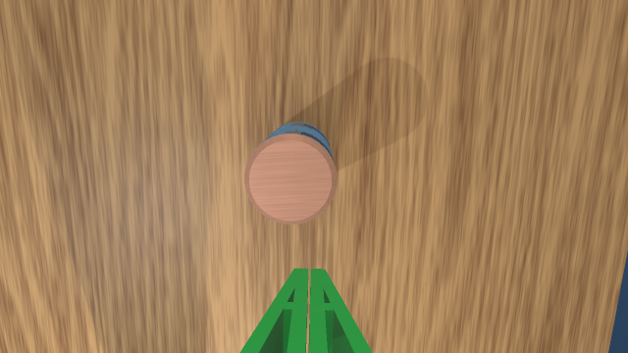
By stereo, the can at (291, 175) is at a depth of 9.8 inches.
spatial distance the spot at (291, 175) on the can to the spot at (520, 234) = 9.8 inches
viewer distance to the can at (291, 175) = 9.8 inches
